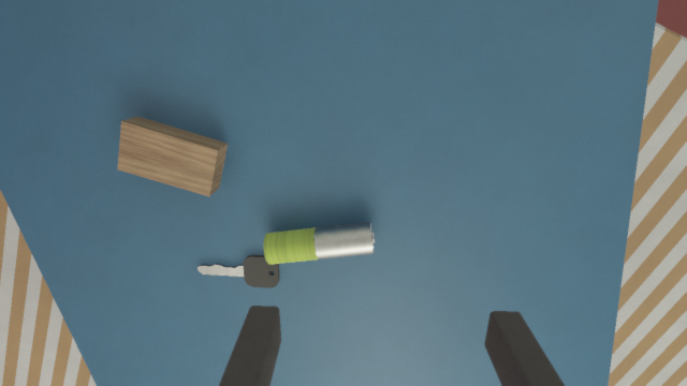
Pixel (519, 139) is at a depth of 22.9 centimetres.
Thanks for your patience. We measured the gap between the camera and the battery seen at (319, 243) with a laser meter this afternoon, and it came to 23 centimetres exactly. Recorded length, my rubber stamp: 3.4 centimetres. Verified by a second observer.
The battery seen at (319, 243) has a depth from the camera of 23 centimetres.
